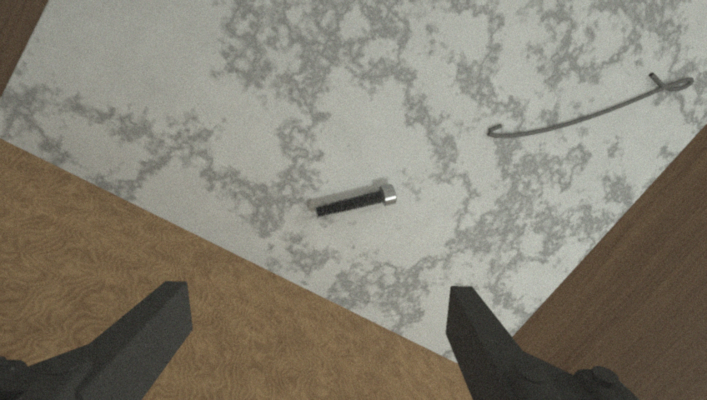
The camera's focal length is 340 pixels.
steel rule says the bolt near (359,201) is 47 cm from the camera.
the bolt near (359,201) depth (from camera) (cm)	47
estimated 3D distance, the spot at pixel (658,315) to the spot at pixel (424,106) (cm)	229.2
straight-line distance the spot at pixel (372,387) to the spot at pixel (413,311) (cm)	19.1
